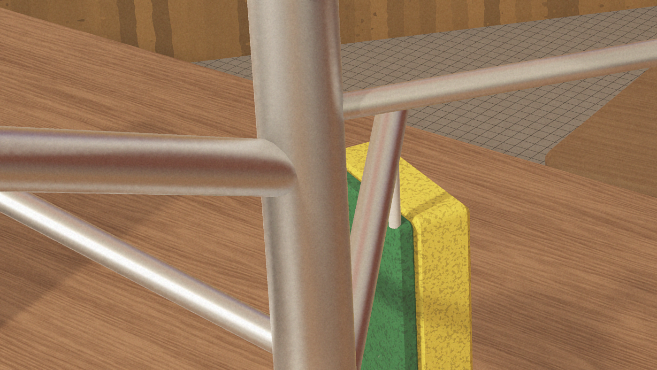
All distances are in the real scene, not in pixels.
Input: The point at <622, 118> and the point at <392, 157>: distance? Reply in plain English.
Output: They're about 1408 mm apart.
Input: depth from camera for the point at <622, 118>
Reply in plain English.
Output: It's roughly 1898 mm from the lens.
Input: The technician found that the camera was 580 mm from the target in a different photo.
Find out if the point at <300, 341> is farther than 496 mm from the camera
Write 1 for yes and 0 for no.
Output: 0
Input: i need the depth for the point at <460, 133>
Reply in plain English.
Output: The point at <460, 133> sits about 2956 mm away.
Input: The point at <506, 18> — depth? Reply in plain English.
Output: About 3345 mm from the camera.
